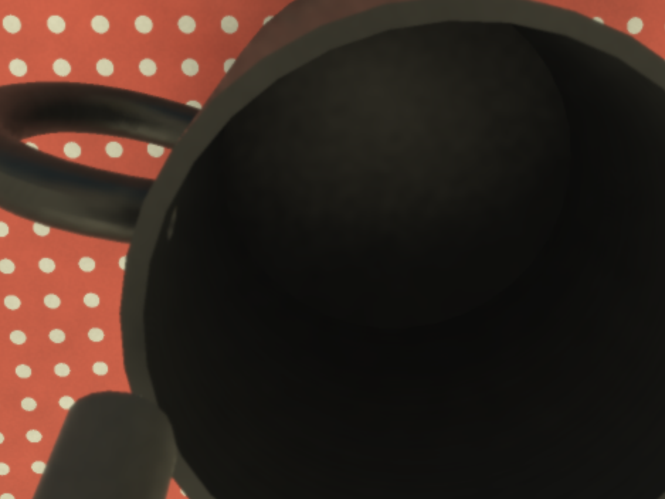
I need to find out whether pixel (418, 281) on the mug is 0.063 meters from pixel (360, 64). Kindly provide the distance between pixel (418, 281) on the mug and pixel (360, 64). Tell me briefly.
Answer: approx 0.056 meters
